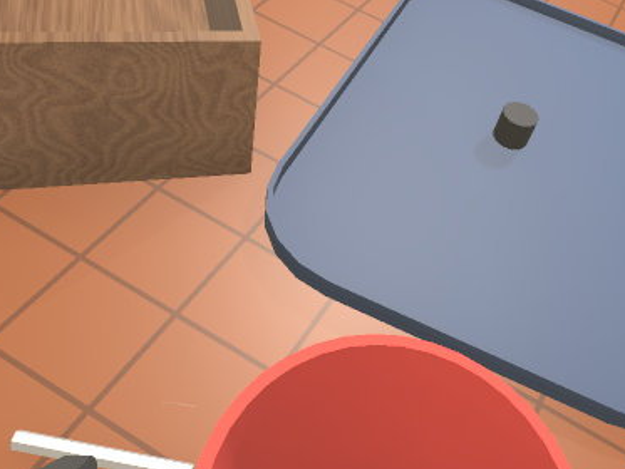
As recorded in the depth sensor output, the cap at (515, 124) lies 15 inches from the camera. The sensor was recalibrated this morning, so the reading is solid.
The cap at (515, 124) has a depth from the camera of 15 inches.
